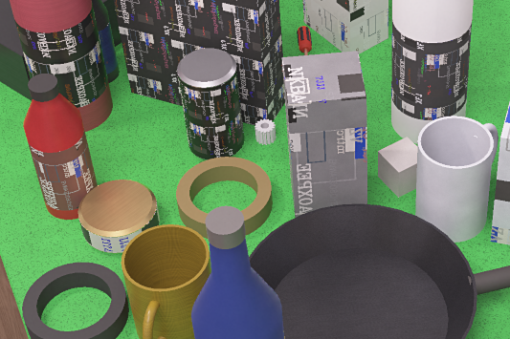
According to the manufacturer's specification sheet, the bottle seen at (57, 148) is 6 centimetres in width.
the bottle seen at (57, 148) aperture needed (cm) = 6
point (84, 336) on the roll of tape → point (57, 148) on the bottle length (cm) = 21
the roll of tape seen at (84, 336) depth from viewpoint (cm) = 122
